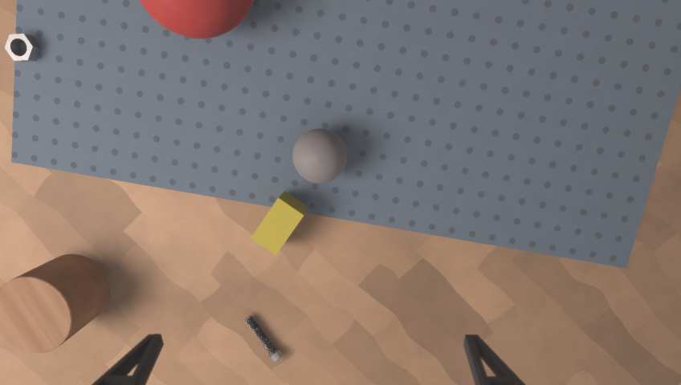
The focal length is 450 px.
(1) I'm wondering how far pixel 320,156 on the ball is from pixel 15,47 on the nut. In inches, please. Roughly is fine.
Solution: 8 inches
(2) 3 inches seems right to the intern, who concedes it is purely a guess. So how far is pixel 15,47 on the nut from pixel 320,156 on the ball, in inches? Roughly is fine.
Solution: 8 inches
